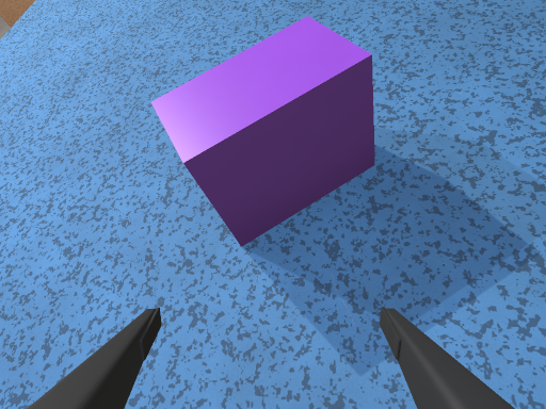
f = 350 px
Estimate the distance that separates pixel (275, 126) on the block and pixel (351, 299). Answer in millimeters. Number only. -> 96
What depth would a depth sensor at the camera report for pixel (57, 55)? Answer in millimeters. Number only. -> 458
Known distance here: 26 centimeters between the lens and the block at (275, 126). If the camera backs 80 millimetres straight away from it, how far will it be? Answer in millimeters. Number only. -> 340
